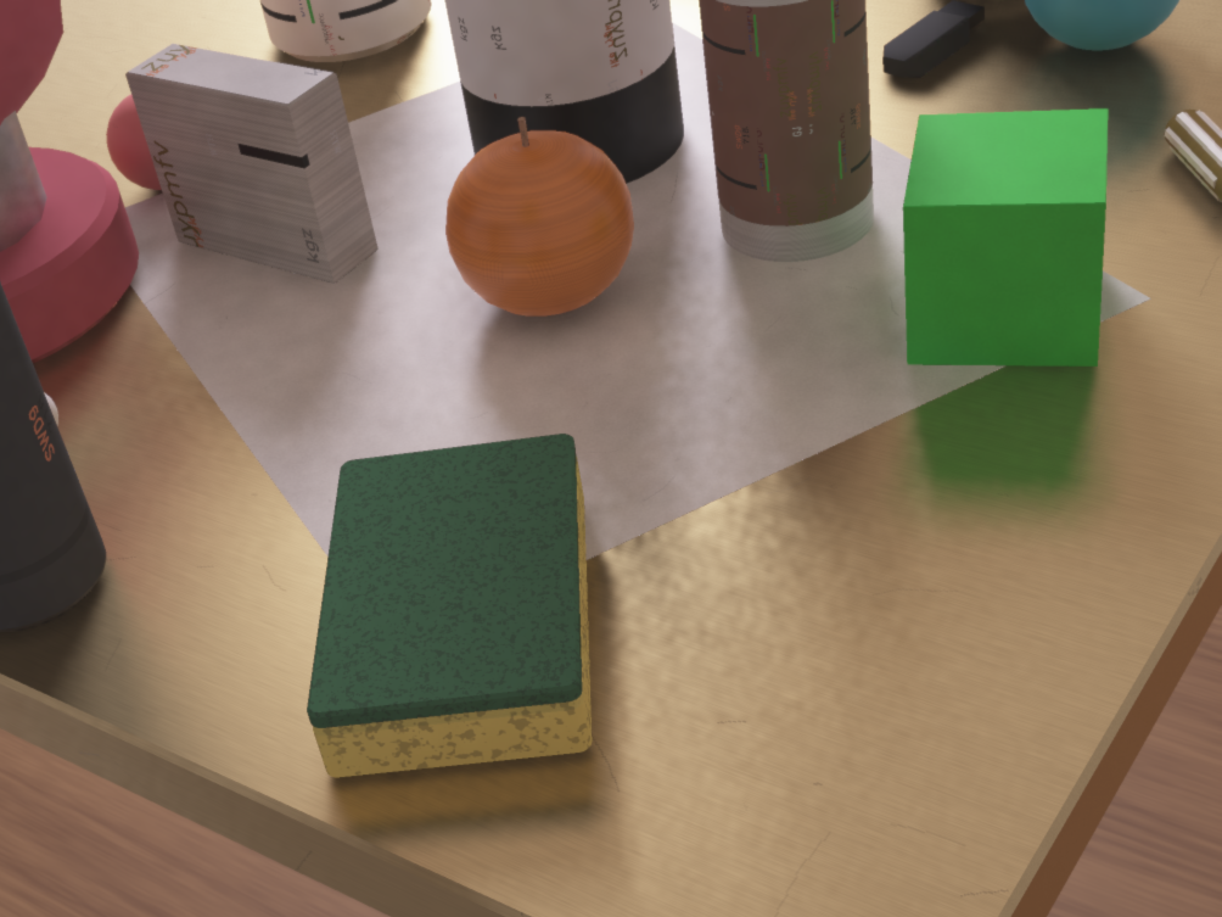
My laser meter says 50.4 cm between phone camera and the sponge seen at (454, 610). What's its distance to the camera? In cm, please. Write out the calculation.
Distance ~ 50.4 cm (your figure)
So the depth is 50.4 cm.
